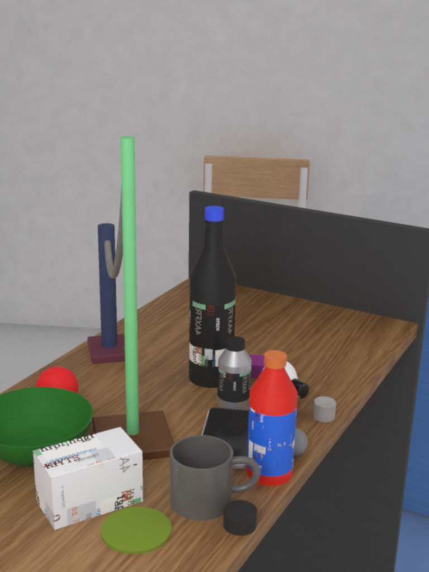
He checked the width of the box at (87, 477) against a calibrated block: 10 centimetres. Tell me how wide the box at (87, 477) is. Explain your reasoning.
Actual size = 10.0 cm (your figure)
There's nothing to calculate: the width is 10.0 cm.
